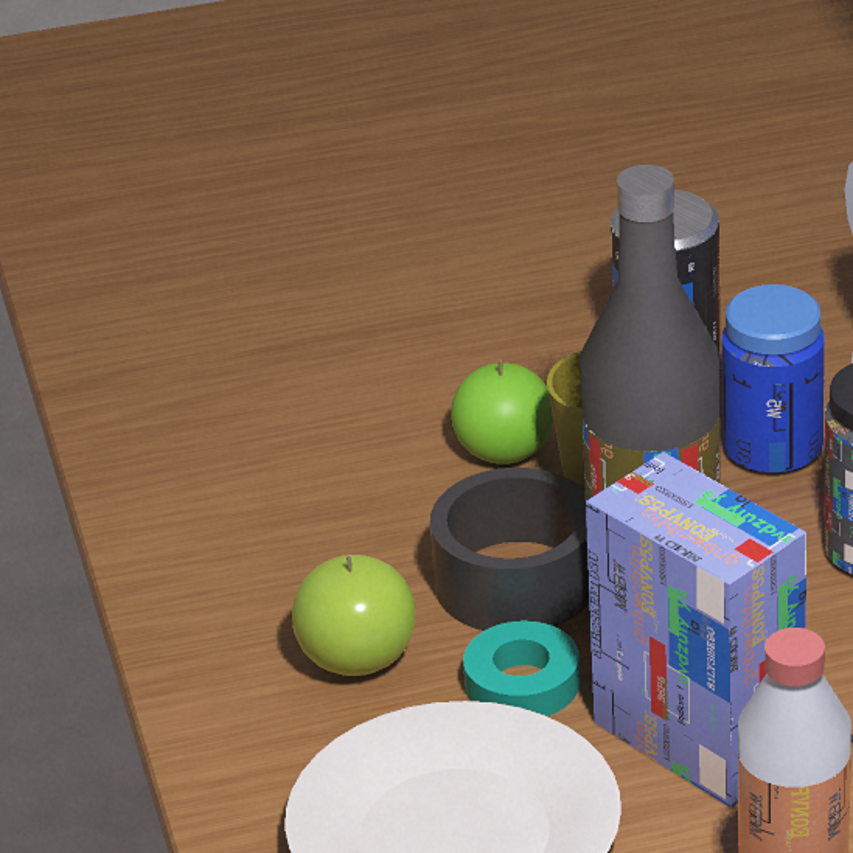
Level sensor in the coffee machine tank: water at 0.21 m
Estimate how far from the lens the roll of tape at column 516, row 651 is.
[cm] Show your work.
Real size ≈ 6.4 cm
Endpoints: (465, 668), (578, 668)
Size in pixels = 578 − 465 = 113 px
Focal length ≈ 3720 px
Depth = focal length × real size ÷ size in pixels = 3720 × 6.4 ÷ 113 = 210.7 cm
